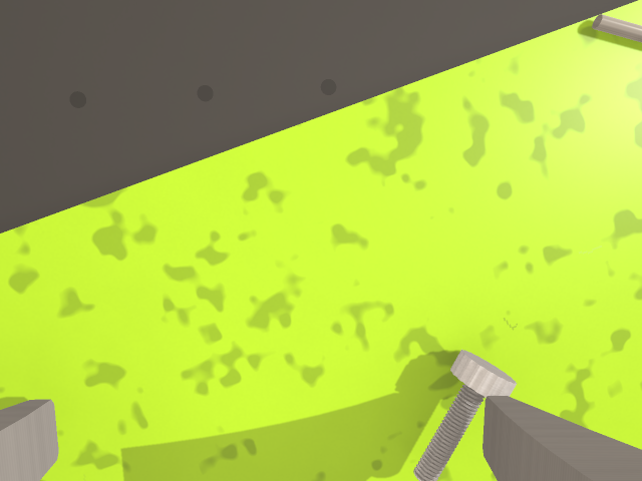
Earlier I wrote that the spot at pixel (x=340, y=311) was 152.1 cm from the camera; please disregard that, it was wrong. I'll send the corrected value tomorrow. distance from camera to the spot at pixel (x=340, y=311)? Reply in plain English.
Looks like 10.2 cm.
